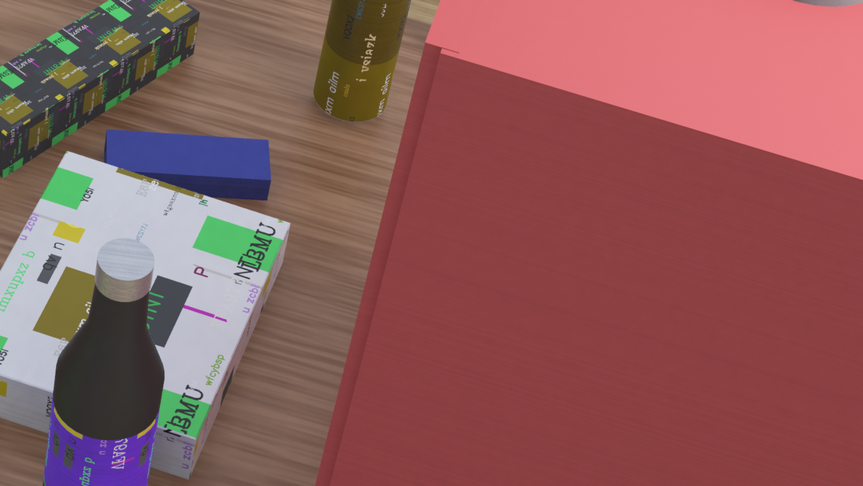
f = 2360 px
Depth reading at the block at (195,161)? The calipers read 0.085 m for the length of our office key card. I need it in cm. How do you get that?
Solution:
Actual size: about 11.2 cm
Edge pixels: (104, 159), (270, 170)
Size in pixels = sqrt((270 - 104)^2 + (170 - 159)^2) = 166 px
Distance from the camera = focal length * actual size / size in pixels = 2360 * 11.2 / 166 = 159.2 cm
